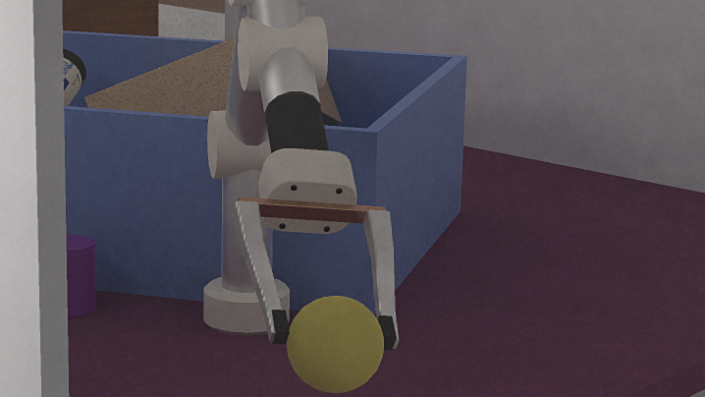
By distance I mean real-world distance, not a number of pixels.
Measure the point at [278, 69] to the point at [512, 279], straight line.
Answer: 0.45 m
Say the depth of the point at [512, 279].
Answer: 1.85 m
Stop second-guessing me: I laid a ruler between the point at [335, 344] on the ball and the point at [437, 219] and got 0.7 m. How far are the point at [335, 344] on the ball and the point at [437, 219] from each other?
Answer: 0.7 m
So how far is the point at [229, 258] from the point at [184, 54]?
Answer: 0.51 m
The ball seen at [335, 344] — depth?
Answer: 1.29 m
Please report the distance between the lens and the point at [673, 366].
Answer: 1.62 m
